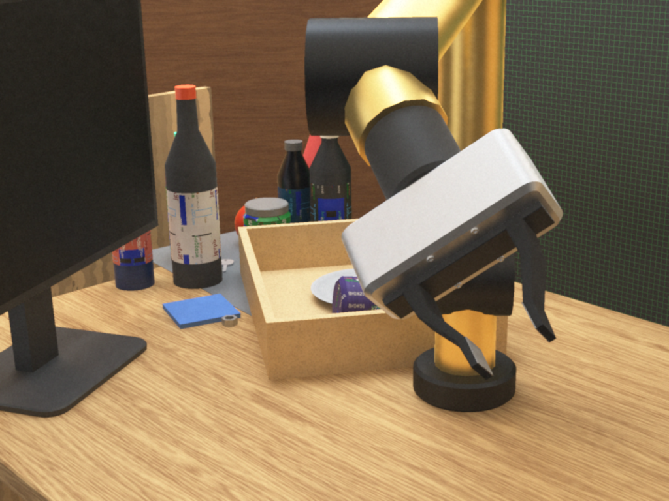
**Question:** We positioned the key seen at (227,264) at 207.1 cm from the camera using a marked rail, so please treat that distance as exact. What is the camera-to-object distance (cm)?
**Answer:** 207.1

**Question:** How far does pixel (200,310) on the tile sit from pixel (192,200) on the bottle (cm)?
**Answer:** 22

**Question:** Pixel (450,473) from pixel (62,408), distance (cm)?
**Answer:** 57.4

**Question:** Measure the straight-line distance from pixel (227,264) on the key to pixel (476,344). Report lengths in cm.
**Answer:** 76.7

